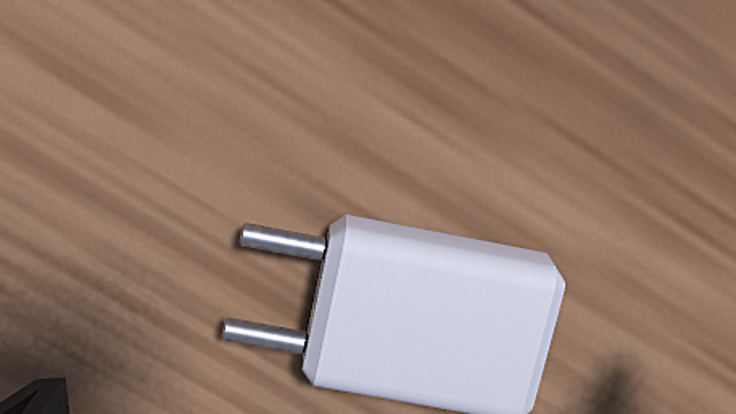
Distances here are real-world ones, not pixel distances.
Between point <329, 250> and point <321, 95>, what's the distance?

2.9 cm.

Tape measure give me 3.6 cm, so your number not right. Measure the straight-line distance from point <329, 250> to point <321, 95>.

3.6 cm.

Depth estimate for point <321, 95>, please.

24.2 cm.

